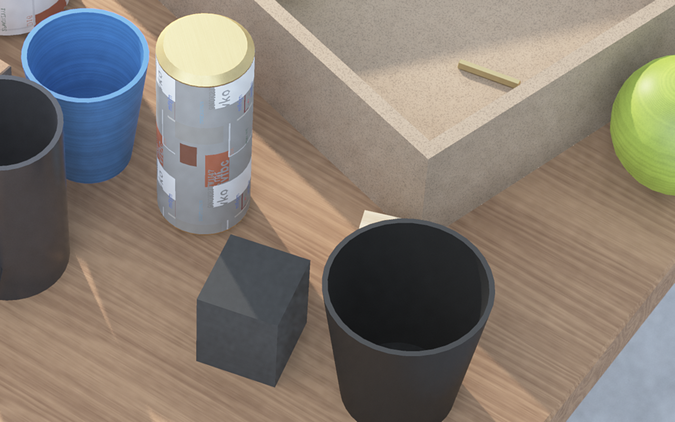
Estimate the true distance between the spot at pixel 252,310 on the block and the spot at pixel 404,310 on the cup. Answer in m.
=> 0.09 meters
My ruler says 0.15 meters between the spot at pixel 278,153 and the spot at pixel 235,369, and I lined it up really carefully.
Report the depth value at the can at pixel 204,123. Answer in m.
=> 1.39 meters
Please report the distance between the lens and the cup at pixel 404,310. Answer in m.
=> 1.4 meters
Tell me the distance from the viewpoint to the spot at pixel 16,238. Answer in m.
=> 1.39 meters
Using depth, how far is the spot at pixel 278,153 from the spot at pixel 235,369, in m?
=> 0.15 meters
